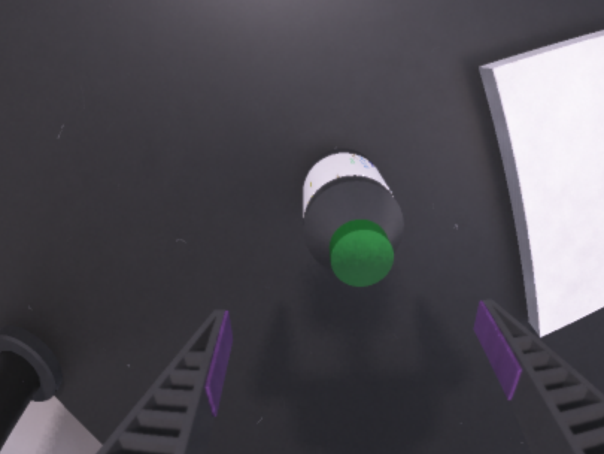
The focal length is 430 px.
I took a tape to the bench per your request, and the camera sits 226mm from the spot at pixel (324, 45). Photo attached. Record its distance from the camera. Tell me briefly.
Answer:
226mm, going by the figure you gave.
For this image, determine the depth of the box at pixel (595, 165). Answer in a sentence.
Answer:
That's 228mm.
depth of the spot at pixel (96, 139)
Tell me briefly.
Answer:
246mm.
